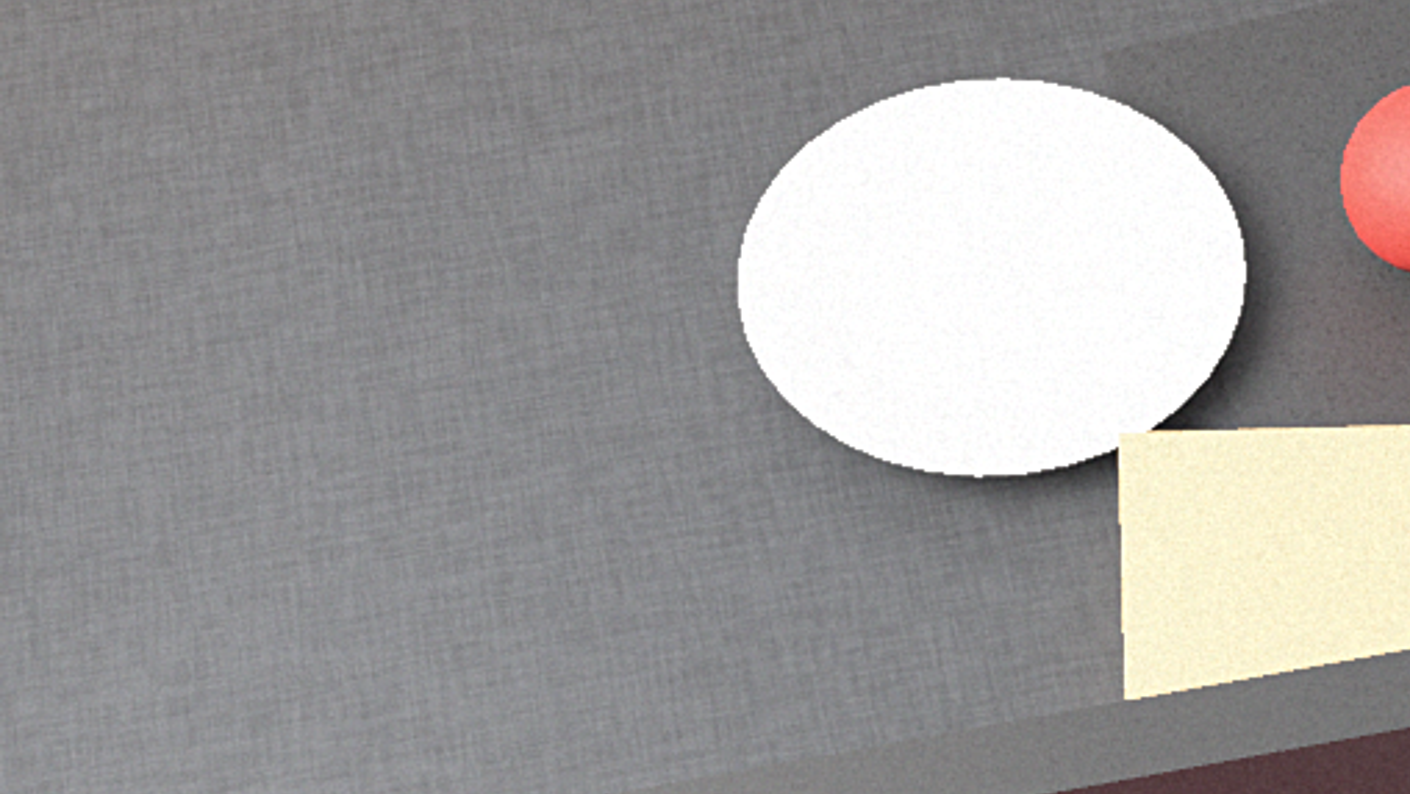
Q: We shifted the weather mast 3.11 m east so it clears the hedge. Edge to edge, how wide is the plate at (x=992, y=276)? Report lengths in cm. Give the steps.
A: Depth ≈ 166.8 cm
Edges: (739, 277), (1242, 277)
Span in the image = 1242 - 739 = 503 px
Focal length ≈ 4440 px
Actual span = depth * span in the image / focal length = 166.8 * 503 / 4440 = 18.9 cm
